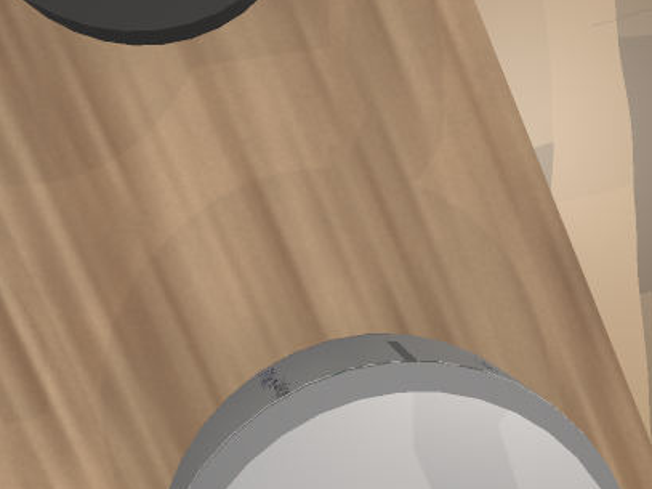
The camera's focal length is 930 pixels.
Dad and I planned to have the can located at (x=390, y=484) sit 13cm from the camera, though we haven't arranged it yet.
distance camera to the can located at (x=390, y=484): 15cm
